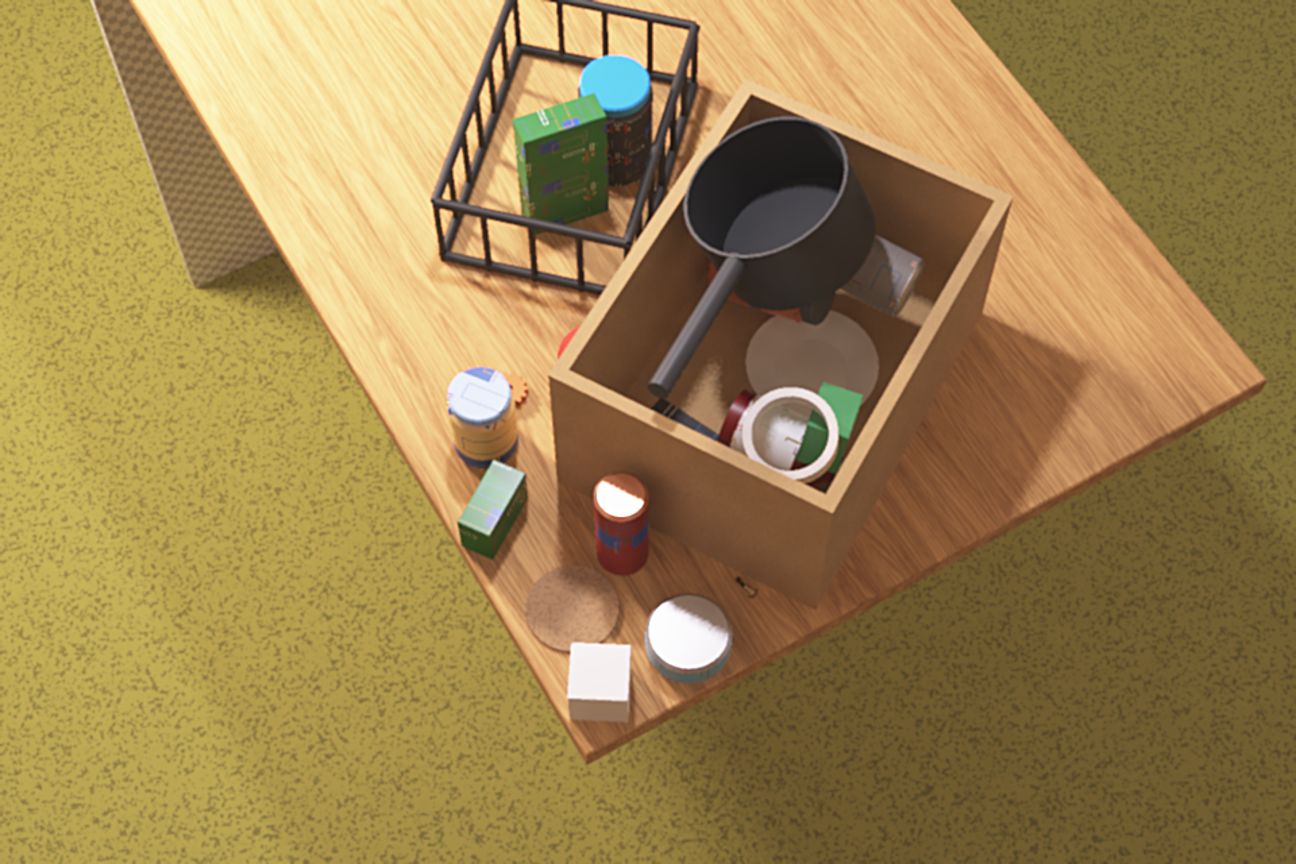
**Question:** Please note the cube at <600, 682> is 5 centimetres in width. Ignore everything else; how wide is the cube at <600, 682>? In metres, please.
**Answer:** 0.05 metres

